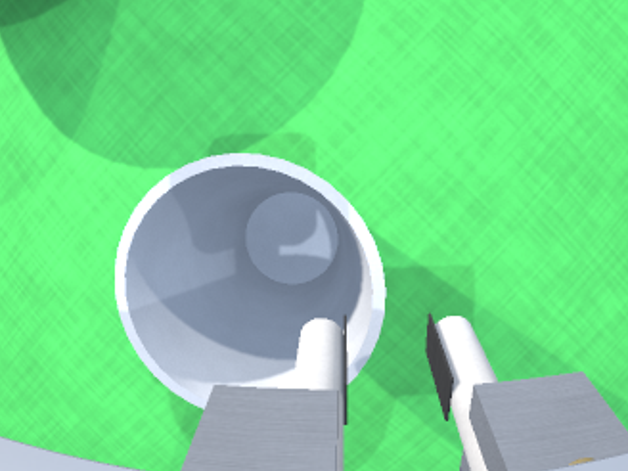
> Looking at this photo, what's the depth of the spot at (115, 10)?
0.22 m.
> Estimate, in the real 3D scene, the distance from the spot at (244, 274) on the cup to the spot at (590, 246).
0.166 m.
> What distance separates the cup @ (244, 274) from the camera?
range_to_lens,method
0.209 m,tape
0.209 m.
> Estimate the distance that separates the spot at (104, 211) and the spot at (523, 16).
0.228 m.
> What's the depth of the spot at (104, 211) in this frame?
0.233 m.
